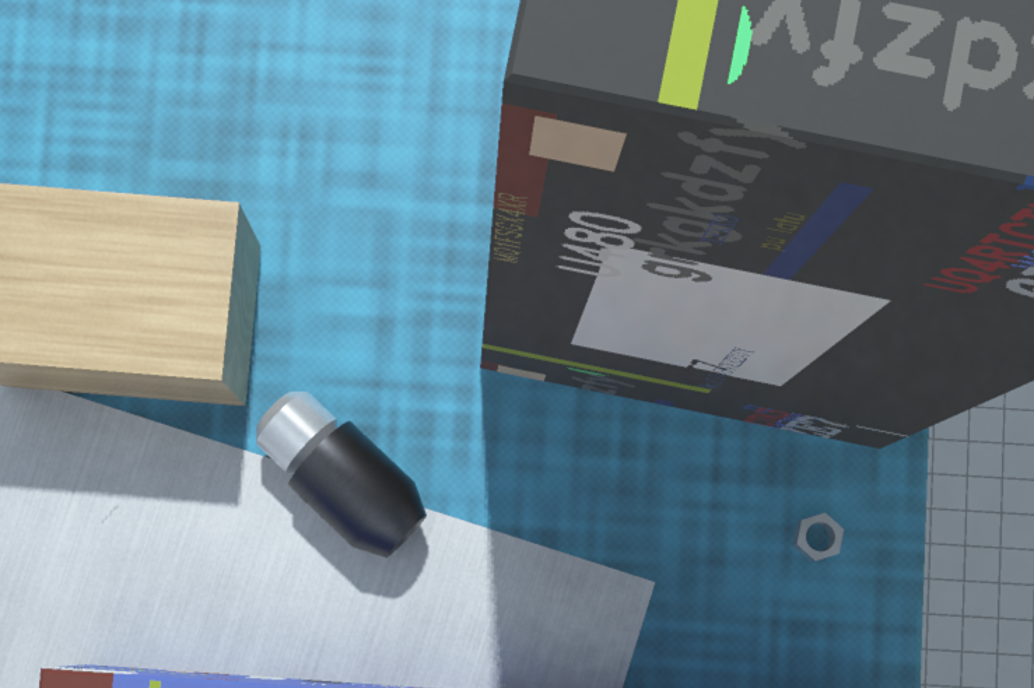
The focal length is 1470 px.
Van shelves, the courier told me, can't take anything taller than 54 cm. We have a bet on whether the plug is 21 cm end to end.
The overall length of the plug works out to 4 cm.
